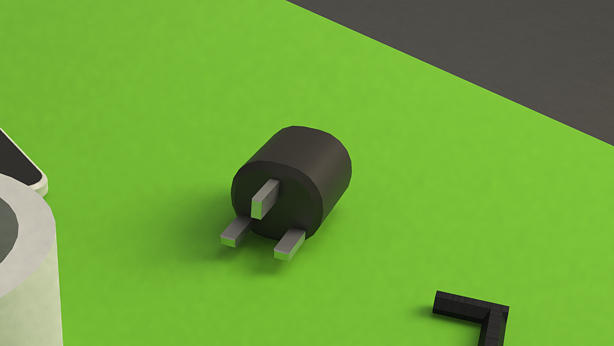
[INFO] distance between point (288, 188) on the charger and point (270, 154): 0.7 inches
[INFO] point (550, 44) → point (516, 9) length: 18.4 inches
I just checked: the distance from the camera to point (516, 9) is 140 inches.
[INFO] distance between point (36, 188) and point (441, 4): 130.9 inches
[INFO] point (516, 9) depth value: 140 inches
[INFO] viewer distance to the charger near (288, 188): 12.6 inches
